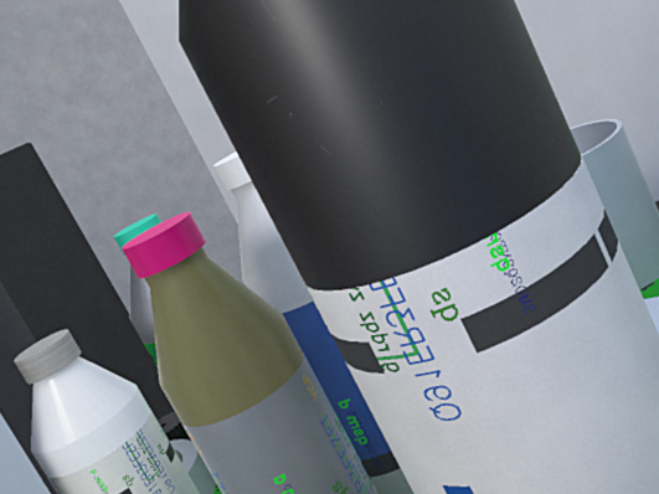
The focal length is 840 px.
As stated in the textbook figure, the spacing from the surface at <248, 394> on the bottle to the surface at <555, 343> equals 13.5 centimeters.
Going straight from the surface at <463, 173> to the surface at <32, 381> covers 28.6 centimeters.
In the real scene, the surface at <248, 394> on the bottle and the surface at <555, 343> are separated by 13.5 centimeters, point to point.
